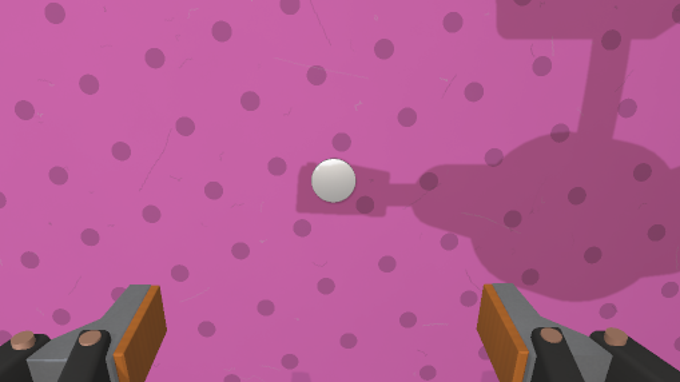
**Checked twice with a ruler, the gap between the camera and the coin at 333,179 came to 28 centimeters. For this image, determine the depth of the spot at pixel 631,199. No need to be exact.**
That's 29 centimeters.

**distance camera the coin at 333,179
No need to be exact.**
From what you told me, 28 centimeters.

